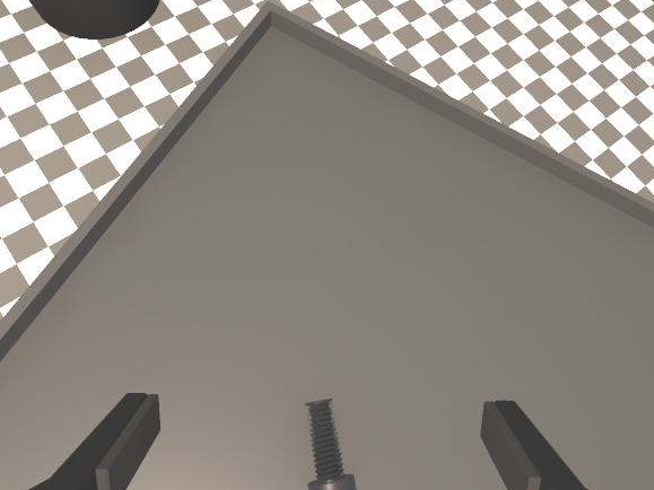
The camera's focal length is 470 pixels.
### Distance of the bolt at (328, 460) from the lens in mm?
The camera sees the bolt at (328, 460) at a depth of 121mm.

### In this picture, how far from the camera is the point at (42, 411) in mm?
Measured from the camera, the point at (42, 411) is 126mm away.

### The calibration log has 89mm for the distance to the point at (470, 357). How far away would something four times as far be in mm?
Going by the figure you gave, it's 356mm.

